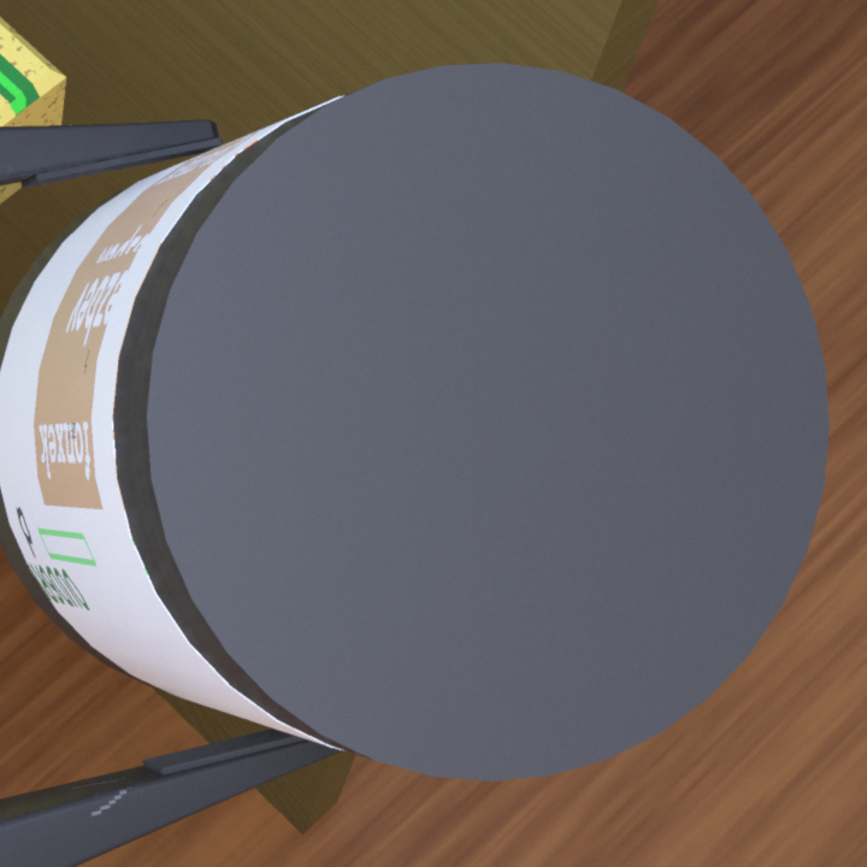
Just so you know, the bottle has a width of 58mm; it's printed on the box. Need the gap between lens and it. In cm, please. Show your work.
Physical size ≈ 5.8 cm (from the question)
Endpoints: (279, 121), (551, 775)
Size in pixels = sqrt((551 - 279)^2 + (775 - 121)^2) = 708 px
Focal length ≈ 3030 px
Distance = focal length * physical size / size in pixels = 3030 * 5.8 / 708 = 24.8 cm
